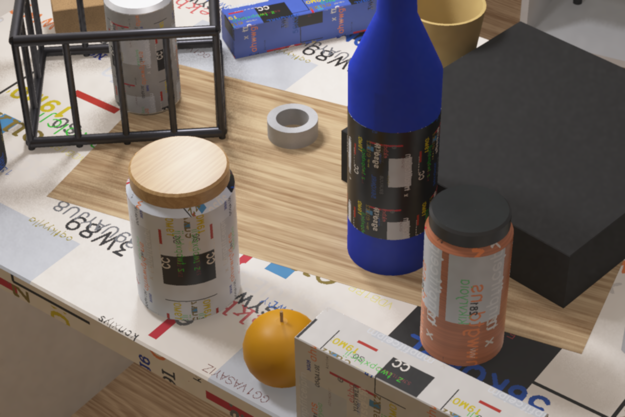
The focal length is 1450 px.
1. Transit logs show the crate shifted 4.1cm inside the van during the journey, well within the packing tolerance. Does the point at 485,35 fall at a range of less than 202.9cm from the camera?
No.
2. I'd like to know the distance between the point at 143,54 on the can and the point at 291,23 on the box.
About 19.3cm.
